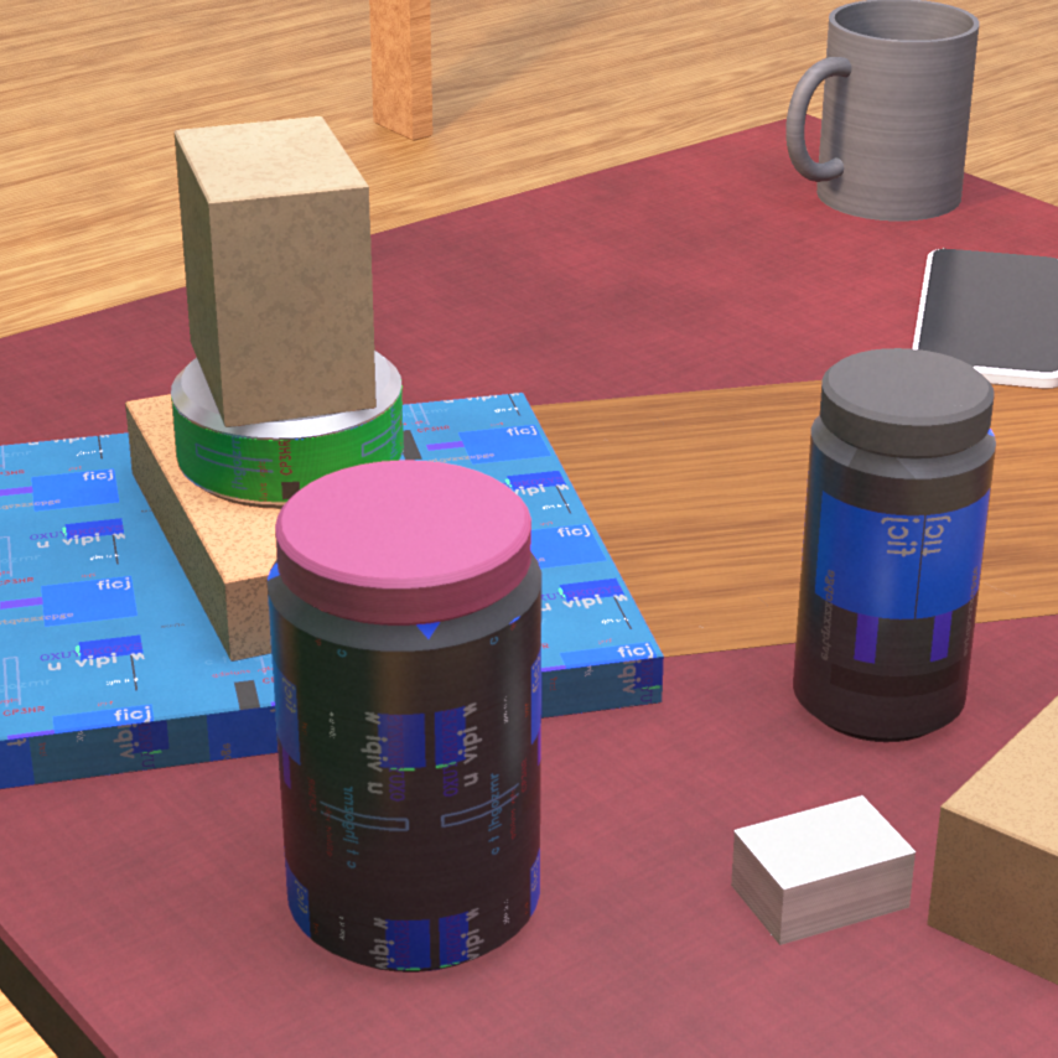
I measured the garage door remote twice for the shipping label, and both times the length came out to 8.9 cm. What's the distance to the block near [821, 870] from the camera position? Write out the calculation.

Actual span ≈ 5.4 cm
Edge pixels: (738, 893), (906, 845)
Span in the image = sqrt((906 - 738)^2 + (893 - 845)^2) = 175 px
Focal length ≈ 2230 px
Distance = focal length * actual span / span in the image = 2230 * 5.4 / 175 = 68.8 cm
